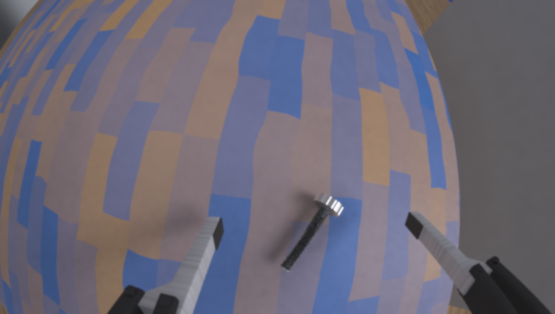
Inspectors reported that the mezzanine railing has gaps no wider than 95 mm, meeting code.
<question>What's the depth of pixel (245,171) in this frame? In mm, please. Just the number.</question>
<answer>134</answer>
